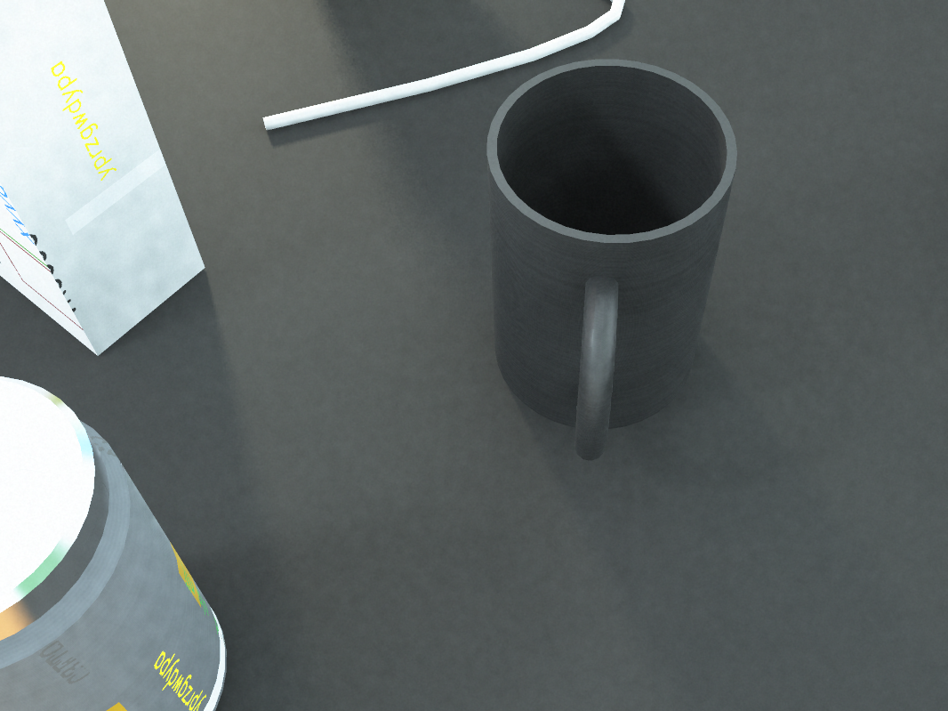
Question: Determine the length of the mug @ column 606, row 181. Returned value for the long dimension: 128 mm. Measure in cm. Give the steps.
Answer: True size ~ 12.8 cm, as given
Answer: 12.8 cm
